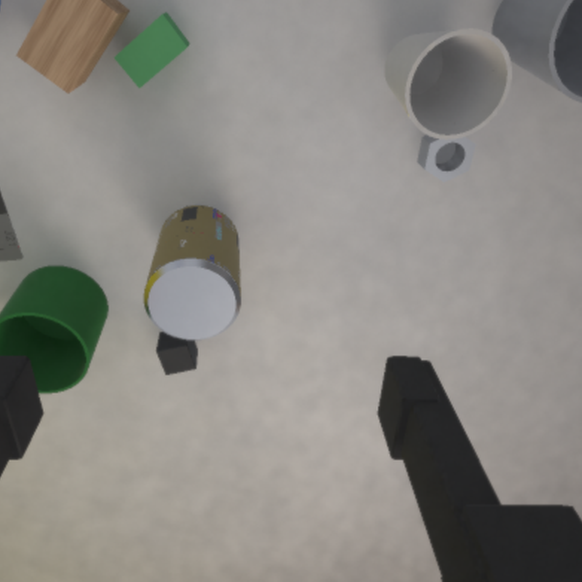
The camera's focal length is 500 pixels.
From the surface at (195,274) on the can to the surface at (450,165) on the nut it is 24.3 cm.
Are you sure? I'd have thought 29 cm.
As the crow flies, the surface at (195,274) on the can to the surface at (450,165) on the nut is 24.3 cm.
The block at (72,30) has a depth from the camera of 32.1 cm.
